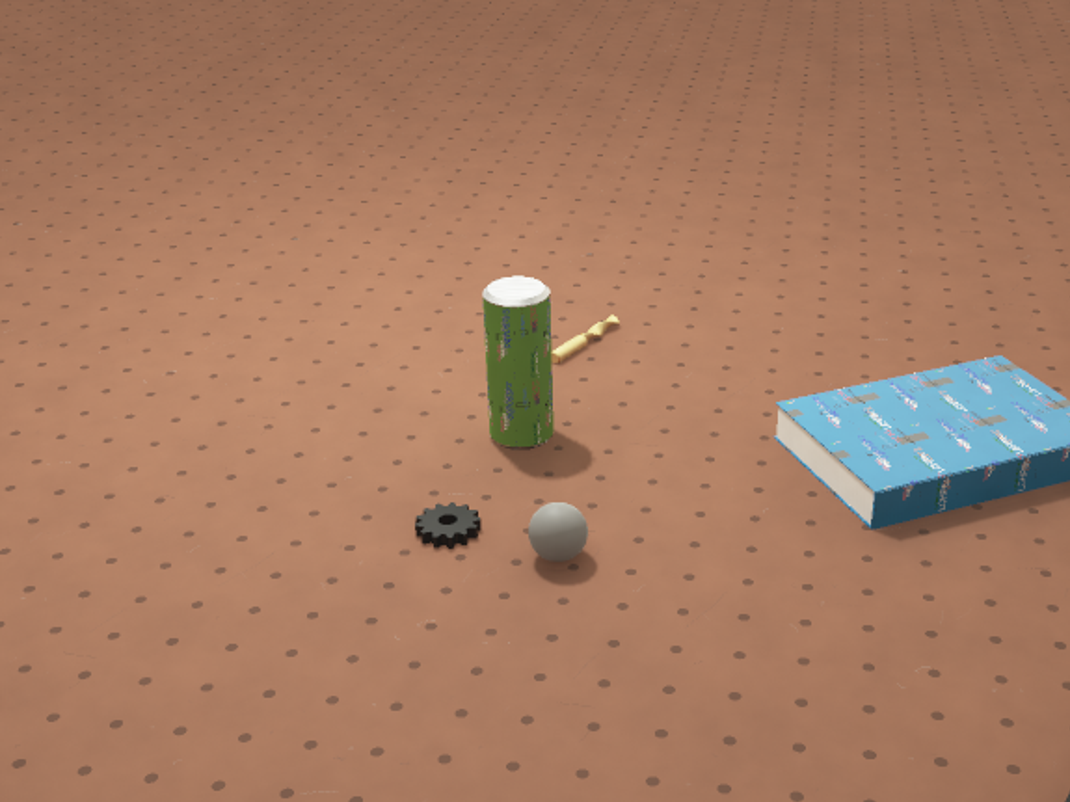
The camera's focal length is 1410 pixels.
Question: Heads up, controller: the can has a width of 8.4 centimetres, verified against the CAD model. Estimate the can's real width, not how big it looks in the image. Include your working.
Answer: Actual span ≈ 8.4 cm (your figure)
There's nothing to calculate: the width is 8.4 cm.
